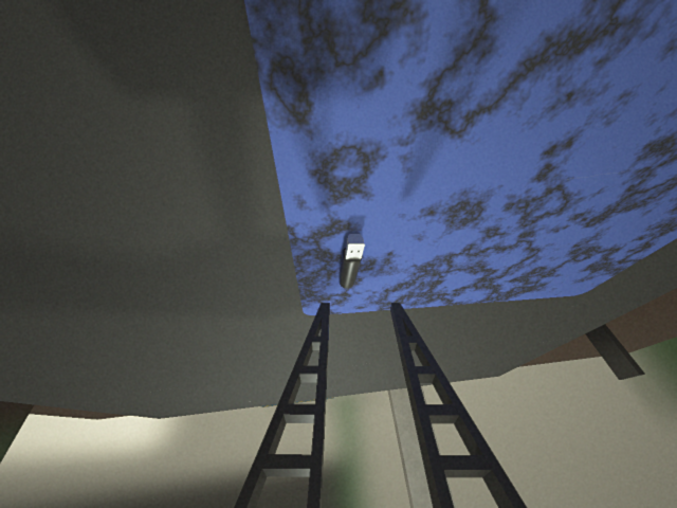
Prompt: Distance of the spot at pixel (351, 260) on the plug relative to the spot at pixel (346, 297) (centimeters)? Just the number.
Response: 6.2

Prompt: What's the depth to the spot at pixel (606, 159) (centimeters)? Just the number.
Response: 10.6

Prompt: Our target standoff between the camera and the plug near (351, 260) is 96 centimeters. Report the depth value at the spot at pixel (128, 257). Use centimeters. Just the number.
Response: 12.7

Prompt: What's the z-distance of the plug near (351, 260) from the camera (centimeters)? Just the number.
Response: 12.8

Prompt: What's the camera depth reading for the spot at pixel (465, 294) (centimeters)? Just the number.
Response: 19.8

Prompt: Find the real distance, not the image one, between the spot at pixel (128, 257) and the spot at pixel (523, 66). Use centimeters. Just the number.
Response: 18.5

